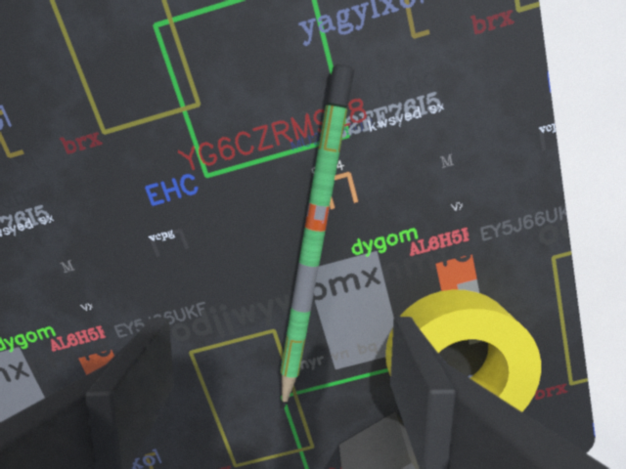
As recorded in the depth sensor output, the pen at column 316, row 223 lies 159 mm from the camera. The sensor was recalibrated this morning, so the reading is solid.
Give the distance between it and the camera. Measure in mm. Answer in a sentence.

The answer is 159 mm.

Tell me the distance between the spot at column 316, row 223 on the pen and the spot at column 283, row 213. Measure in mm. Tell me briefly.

15 mm

